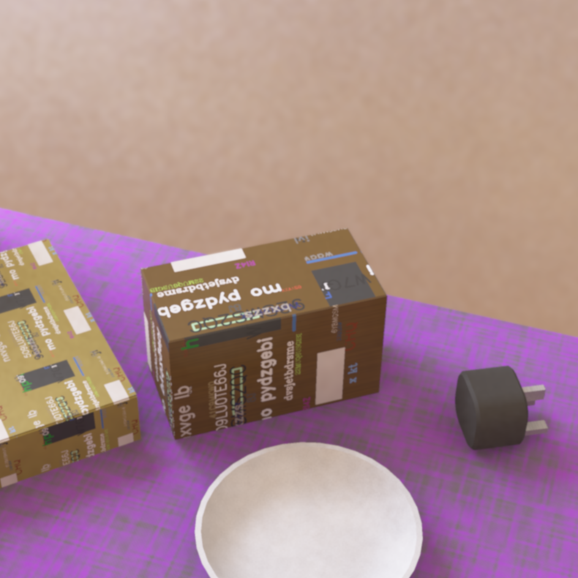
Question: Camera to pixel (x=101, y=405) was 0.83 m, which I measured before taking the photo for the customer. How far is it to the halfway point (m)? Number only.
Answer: 0.415

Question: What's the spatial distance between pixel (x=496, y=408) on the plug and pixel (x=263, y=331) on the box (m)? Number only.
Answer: 0.159

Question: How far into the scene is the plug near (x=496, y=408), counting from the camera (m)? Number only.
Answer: 0.833

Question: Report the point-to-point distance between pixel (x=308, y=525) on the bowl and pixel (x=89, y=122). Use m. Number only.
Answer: 0.614

